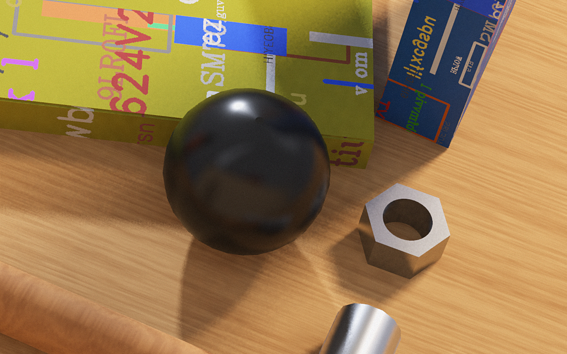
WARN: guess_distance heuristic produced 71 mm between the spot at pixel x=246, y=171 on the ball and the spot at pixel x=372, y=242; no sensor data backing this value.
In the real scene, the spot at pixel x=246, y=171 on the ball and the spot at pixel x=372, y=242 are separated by 75 mm, point to point.
